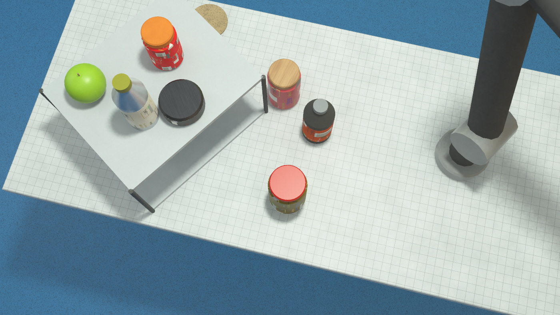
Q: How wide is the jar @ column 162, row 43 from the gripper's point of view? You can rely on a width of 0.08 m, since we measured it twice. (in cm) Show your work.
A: True size ≈ 8.0 cm (as stated)
Answer: 8.0 cm
